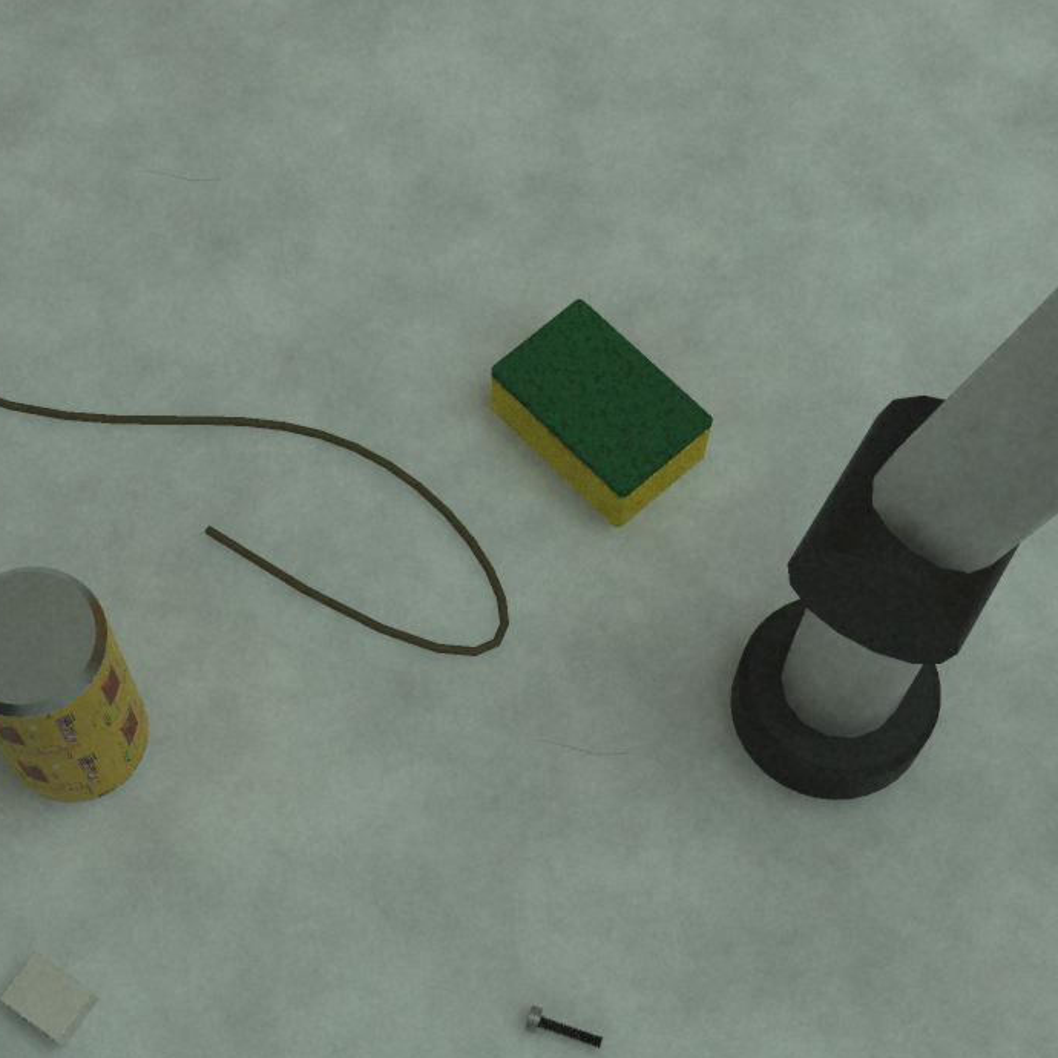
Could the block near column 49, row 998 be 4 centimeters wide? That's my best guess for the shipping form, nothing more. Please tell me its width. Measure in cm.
Roughly 3.4 centimeters.
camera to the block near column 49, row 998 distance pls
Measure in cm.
Roughly 82.8 centimeters.
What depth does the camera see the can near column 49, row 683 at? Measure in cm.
Roughly 77.3 centimeters.
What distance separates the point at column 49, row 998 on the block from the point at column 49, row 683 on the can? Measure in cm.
Roughly 14.9 centimeters.
